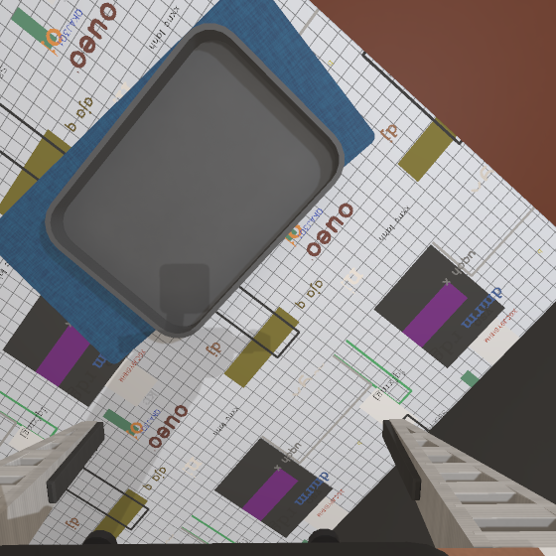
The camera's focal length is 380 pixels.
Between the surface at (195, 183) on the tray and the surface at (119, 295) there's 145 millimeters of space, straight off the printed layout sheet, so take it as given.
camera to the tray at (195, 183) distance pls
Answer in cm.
That's 40.7 cm.
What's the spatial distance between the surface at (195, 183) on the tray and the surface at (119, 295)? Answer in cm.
I'll go with the given 14.5 cm.
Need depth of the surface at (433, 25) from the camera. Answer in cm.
106.6 cm from the camera.
